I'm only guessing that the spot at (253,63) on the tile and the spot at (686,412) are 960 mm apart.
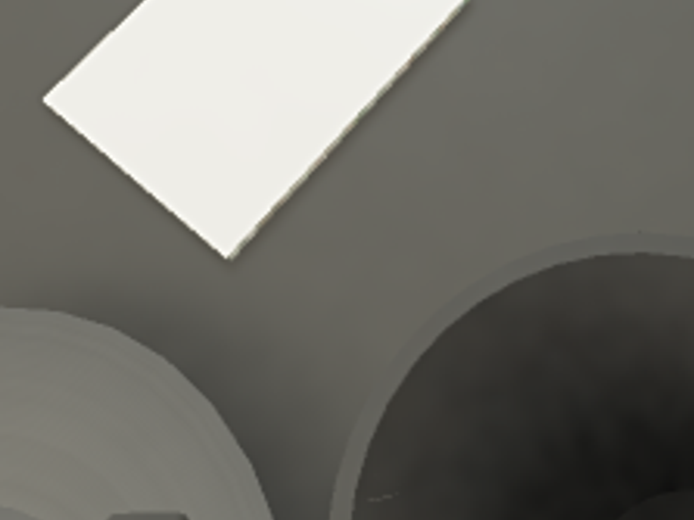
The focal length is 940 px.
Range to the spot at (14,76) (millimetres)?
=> 349
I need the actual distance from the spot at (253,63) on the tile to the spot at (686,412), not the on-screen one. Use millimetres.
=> 189
